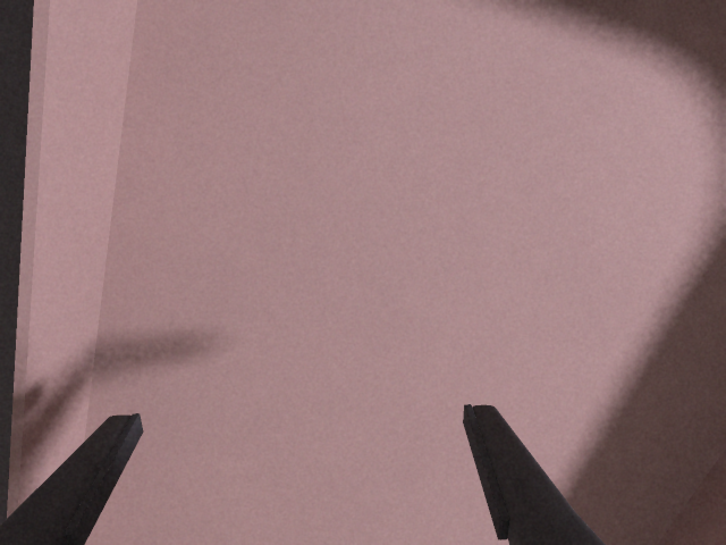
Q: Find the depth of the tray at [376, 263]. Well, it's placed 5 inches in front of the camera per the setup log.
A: 5 inches
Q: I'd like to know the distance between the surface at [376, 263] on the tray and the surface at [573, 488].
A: 3 inches
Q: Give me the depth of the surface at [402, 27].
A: 4 inches
